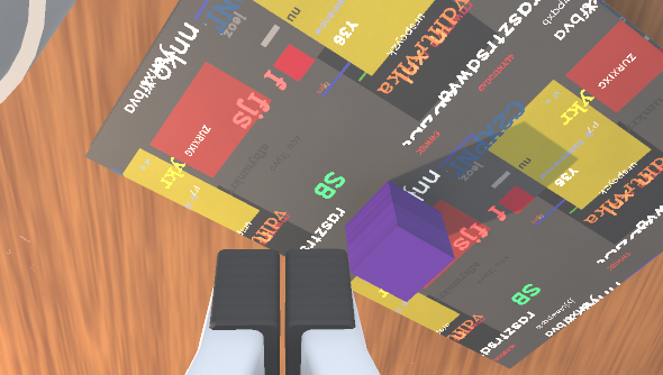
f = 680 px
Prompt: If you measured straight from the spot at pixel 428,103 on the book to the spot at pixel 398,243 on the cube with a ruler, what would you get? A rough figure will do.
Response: 2 inches

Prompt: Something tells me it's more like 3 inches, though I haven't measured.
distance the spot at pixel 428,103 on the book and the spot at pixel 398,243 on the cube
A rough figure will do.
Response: 2 inches

